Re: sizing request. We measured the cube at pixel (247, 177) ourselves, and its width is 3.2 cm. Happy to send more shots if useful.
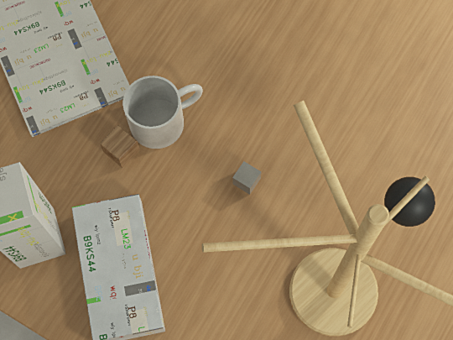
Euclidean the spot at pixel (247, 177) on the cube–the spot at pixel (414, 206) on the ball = 31.2 cm.
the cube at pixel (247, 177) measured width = 3.2 cm.
